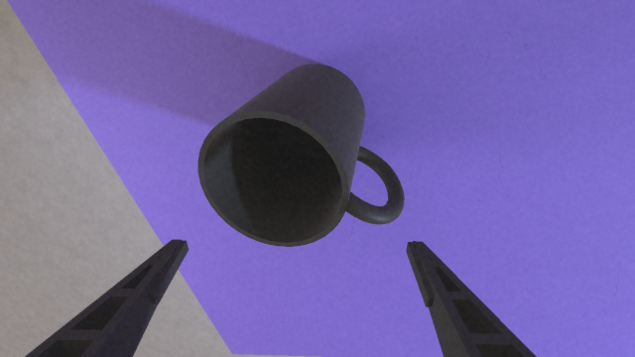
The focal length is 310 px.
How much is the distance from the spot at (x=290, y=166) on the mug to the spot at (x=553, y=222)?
Looks like 0.207 m.
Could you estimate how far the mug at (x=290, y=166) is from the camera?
Close to 0.23 m.
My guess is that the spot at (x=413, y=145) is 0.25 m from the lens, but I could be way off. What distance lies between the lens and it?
Roughly 0.233 m from the viewpoint.
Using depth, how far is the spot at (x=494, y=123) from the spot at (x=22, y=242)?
2.614 m
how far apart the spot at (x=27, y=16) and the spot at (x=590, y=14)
Roughly 0.385 m.
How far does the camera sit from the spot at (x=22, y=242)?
I'd estimate 1.924 m.
